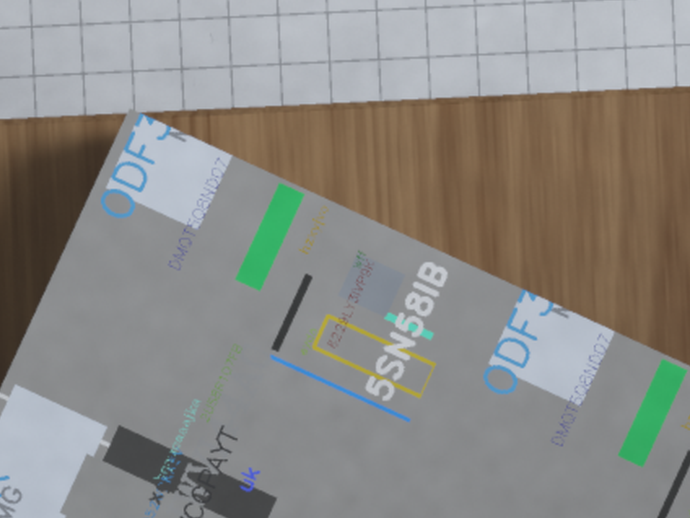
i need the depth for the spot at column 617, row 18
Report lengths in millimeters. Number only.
1374
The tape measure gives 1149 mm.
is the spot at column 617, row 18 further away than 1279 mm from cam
No.
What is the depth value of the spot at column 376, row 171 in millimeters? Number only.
613
